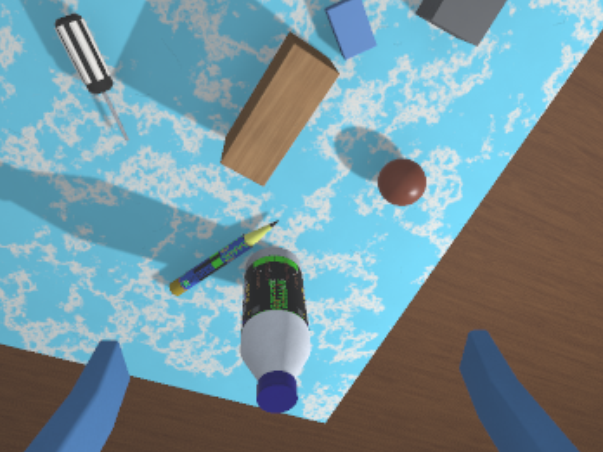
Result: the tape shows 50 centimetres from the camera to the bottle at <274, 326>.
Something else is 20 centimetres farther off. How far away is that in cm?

70 centimetres

